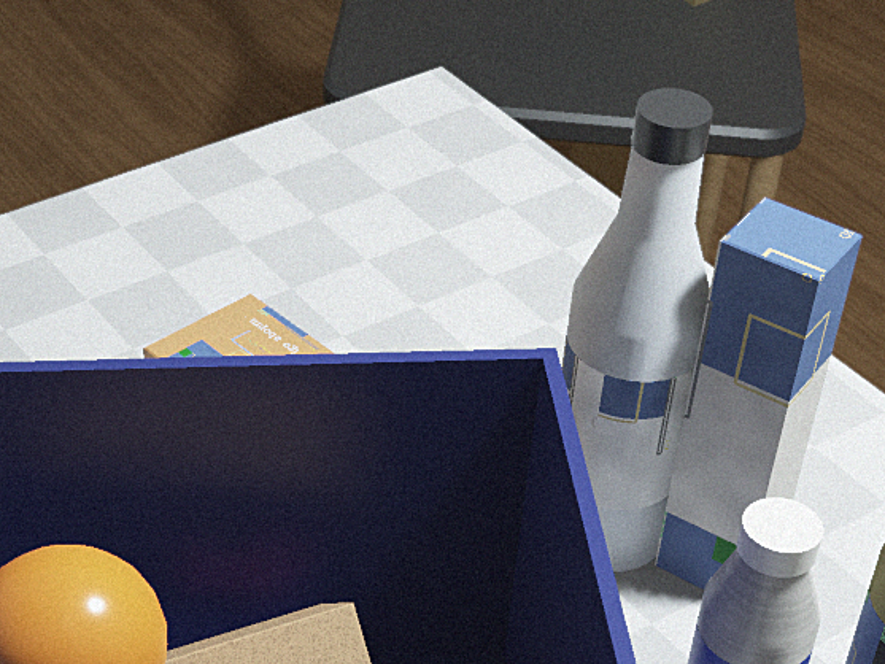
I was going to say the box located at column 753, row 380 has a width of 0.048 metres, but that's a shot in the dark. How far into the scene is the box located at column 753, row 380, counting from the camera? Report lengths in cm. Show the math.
Actual size ≈ 5.5 cm
Opposite edges: (692, 382), (813, 414)
Apparent size = √((813 − 692)² + (414 − 382)²) = 125 px
Focal length ≈ 1930 px
Depth = focal length × actual size / apparent size = 1930 × 5.5 / 125 = 84.9 cm
